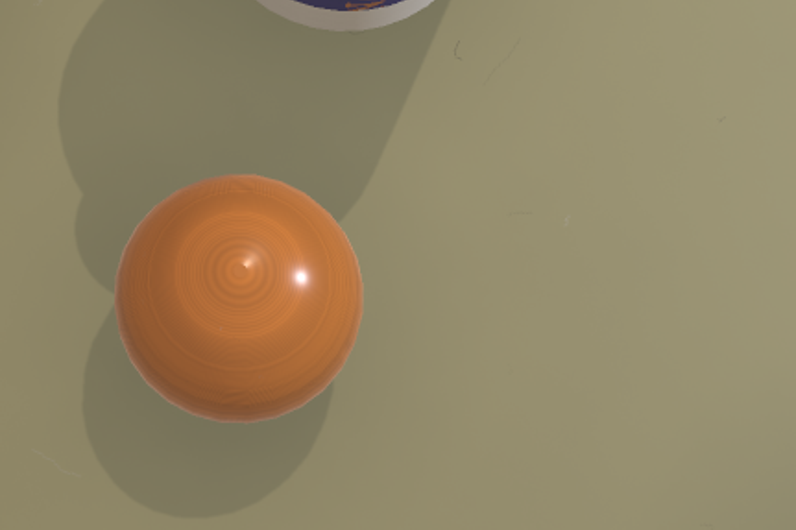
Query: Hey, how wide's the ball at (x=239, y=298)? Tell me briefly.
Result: Maybe 0.055 m.
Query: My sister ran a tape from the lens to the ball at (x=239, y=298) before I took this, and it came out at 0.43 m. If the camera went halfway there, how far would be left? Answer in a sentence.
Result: That comes to 0.215 m.
